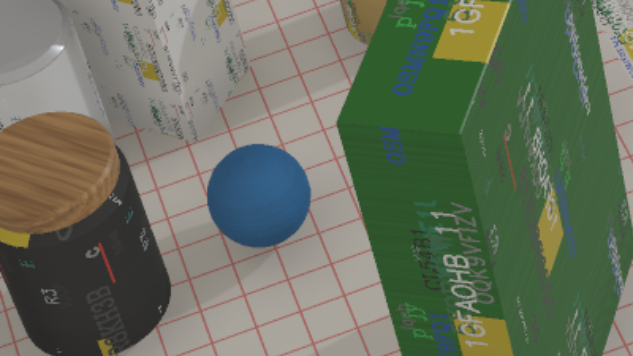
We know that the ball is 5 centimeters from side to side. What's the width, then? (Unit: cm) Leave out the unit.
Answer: 5
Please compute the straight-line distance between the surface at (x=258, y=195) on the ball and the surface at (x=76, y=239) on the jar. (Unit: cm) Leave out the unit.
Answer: 10
